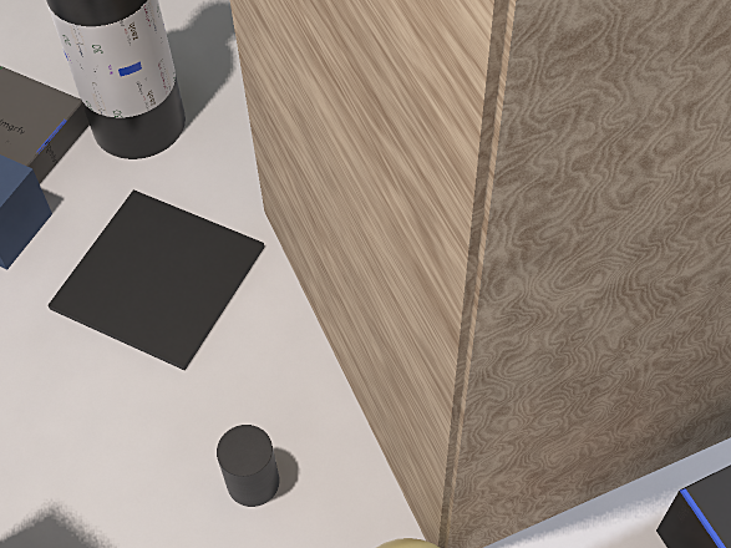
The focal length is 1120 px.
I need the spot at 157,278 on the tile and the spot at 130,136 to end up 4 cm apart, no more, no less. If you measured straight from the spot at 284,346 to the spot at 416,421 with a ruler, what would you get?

About 16 cm

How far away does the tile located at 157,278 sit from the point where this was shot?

About 65 cm

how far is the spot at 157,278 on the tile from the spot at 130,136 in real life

About 10 cm

